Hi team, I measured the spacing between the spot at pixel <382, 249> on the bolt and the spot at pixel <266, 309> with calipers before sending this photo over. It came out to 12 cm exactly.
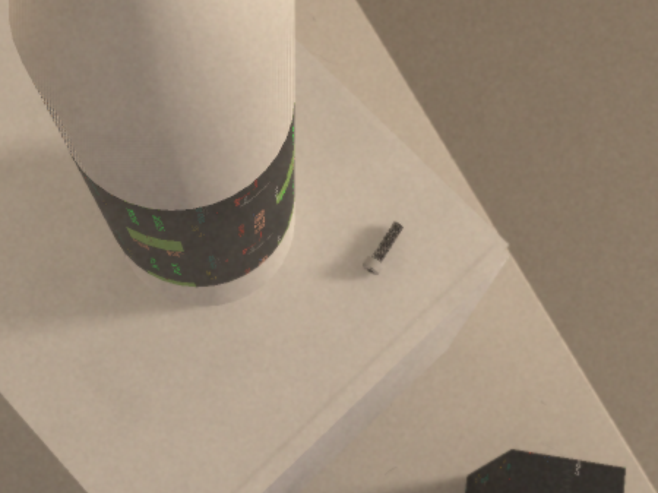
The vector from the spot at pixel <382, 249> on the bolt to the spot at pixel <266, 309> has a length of 12 cm.
